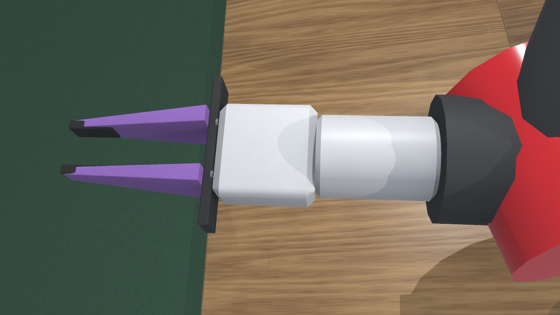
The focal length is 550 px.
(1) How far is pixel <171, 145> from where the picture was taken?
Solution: Roughly 1.508m
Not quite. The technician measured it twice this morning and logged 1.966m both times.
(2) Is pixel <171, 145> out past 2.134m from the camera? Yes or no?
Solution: No
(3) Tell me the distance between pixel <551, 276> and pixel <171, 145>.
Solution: Roughly 1.647m
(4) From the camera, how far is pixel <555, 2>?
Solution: Roughly 0.355m
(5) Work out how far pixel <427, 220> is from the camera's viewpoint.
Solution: Roughly 0.637m
